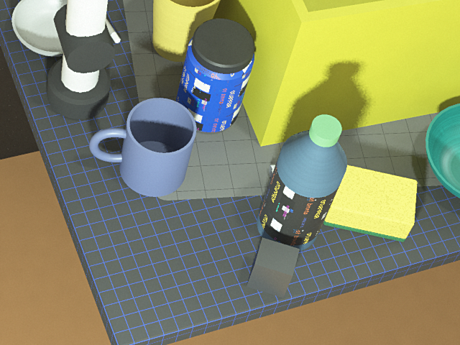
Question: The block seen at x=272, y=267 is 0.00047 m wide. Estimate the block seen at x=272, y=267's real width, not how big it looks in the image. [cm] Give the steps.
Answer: 0.00047 m can't be right, so I'll go by the picture.
Distance from the camera ≈ 130.1 cm
Edge pixels: (253, 261), (293, 274)
Apparent span = √((293 - 253)² + (274 - 261)²) = 42 px
Focal length ≈ 1270 px
Actual span = distance from the camera · apparent span / focal length = 130.1 · 42 / 1270 = 4.3 cm
